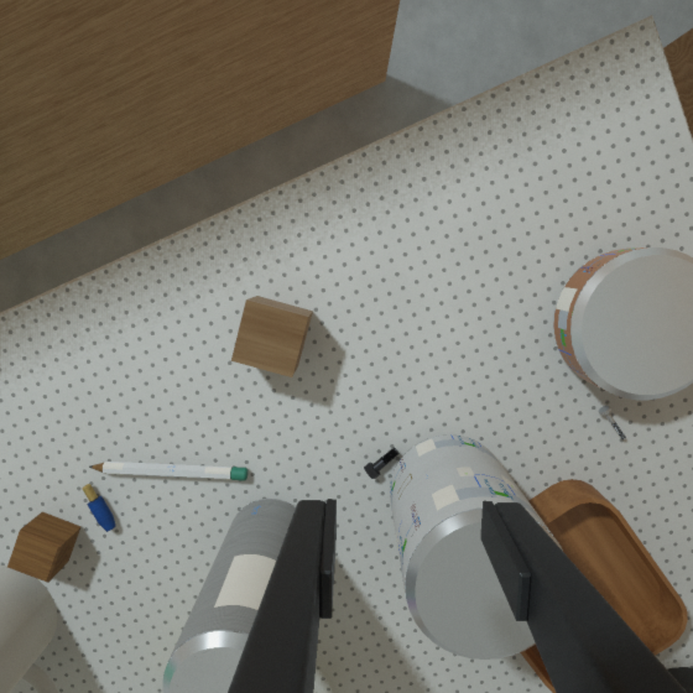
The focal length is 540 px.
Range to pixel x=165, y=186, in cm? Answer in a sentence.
That's 122 cm.
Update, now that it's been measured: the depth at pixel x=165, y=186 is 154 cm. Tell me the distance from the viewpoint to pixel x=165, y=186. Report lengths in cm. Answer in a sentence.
The depth is 154 cm.
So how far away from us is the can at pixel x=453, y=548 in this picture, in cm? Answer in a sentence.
That's 30 cm.
